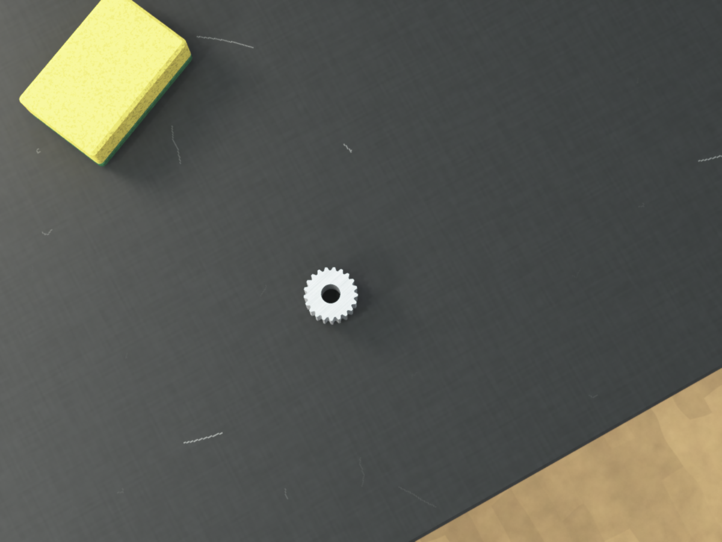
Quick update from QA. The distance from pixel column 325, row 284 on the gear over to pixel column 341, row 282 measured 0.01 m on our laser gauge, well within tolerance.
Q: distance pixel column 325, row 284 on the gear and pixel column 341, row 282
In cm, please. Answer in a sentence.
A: The answer is 1 cm.
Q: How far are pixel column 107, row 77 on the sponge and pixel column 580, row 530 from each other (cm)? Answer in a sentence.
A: It comes to 123.4 cm.
